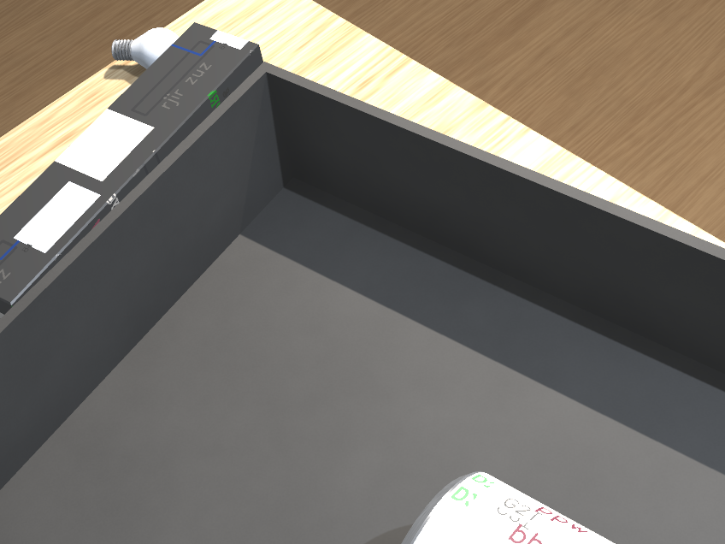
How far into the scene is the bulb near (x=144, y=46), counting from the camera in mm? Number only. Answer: 649
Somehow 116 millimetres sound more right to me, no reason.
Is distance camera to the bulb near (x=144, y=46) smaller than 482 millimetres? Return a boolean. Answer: false
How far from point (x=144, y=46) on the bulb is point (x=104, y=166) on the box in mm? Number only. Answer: 106
